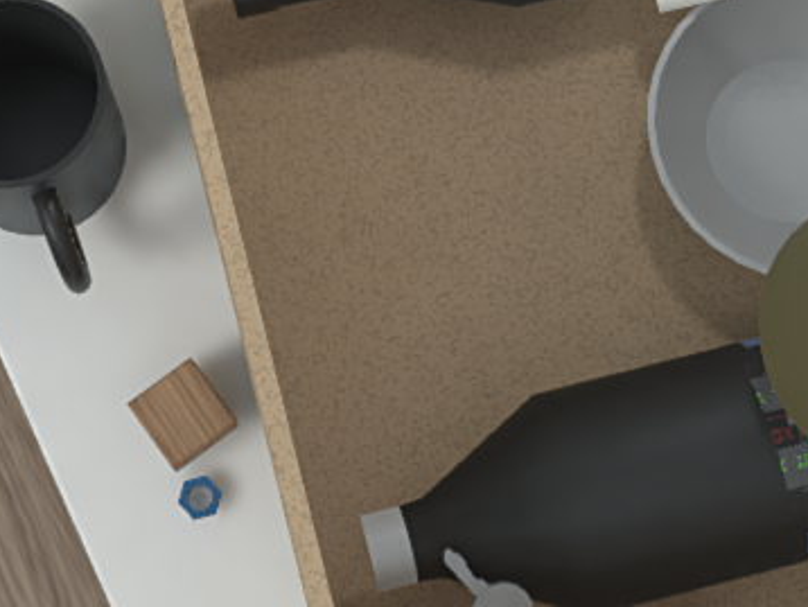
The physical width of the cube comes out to 3.1 cm.
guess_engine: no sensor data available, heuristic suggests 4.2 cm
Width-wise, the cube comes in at 3.1 cm.
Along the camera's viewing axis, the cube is 88.9 cm out.
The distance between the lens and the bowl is 94.2 cm.
